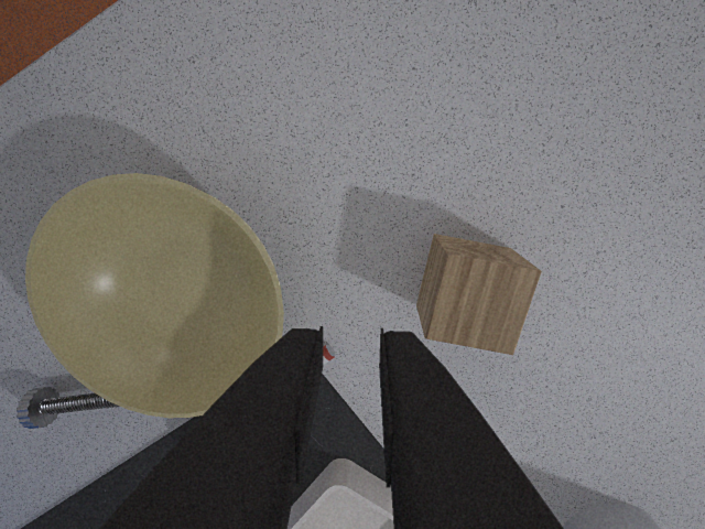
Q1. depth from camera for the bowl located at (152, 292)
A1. 27.3 cm

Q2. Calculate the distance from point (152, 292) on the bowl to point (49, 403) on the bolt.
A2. 11.7 cm

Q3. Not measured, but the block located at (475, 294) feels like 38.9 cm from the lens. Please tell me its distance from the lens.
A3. 21.2 cm

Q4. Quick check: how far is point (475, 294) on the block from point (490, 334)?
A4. 2.5 cm

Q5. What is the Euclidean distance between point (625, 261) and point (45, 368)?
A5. 41.8 cm

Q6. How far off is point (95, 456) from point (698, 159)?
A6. 47.6 cm

